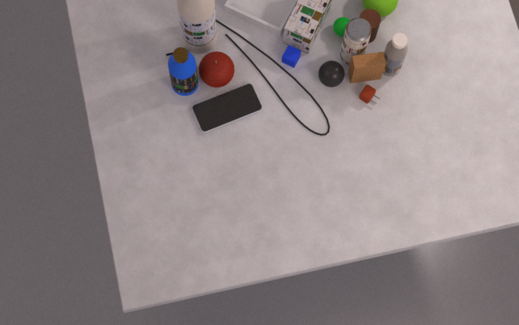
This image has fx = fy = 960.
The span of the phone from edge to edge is 0.07 meters.
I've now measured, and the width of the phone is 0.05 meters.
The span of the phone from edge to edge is 0.05 meters.
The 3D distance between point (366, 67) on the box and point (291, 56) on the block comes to 0.12 meters.
